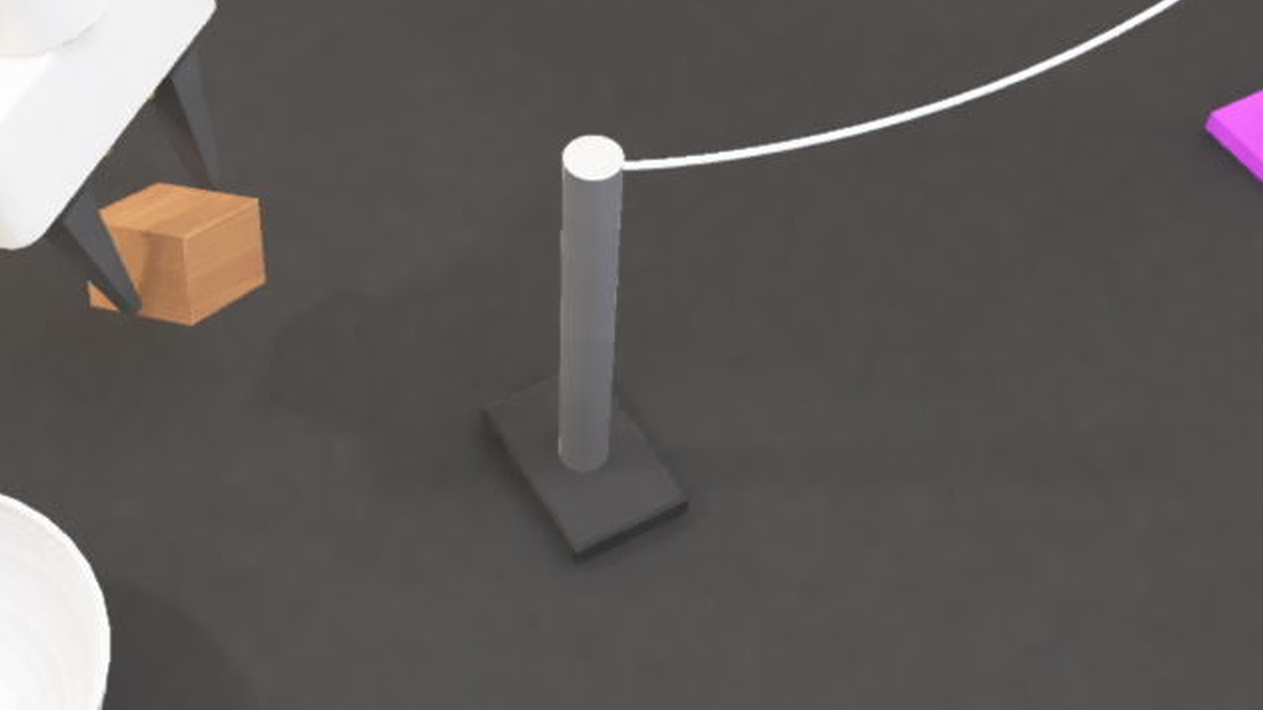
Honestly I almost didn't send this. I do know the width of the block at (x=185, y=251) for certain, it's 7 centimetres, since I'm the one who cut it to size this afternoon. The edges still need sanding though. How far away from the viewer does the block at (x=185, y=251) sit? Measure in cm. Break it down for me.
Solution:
Physical size = 7.0 cm (given)
Endpoints: (129, 272), (259, 221)
Size in pixels = sqrt((259 - 129)^2 + (272 - 221)^2) = 140 px
Focal length: about 1830 px
Distance from the camera = focal length * physical size / size in pixels = 1830 * 7.0 / 140 = 91.5 cm
